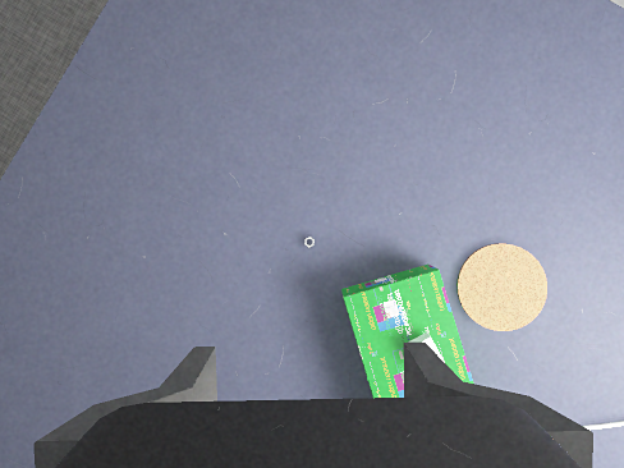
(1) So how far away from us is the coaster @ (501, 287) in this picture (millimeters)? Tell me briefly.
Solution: Approximately 435 millimetres.
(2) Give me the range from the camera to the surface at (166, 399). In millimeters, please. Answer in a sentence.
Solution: I'd estimate 105 millimetres.
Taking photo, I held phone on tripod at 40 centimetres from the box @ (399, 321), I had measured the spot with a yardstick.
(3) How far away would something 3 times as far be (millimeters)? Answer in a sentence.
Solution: It works out to 1200 millimetres.
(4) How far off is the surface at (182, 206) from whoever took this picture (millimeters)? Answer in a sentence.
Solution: That's 443 millimetres.
